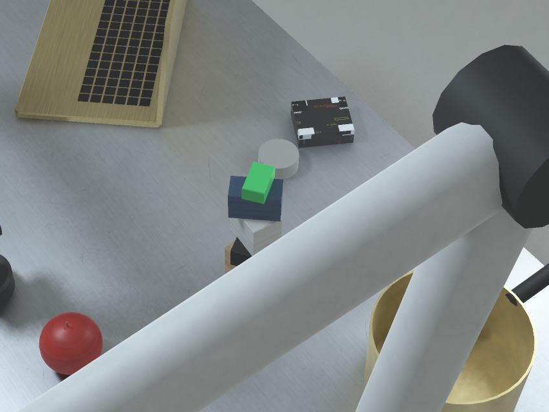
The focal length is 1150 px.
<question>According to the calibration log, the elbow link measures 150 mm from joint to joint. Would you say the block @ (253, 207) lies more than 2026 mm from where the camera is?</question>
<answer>no</answer>
